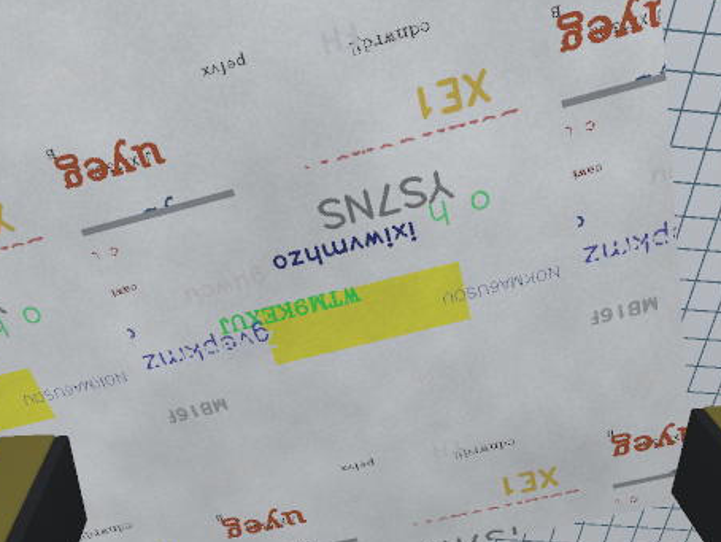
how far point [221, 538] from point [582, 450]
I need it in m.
0.106 m
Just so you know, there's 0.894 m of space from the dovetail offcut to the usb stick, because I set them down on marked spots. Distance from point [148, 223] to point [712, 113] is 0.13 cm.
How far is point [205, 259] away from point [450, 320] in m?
0.062 m
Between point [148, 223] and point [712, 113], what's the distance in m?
About 0.128 m, going by the photo. Is 0.13 cm a typo?
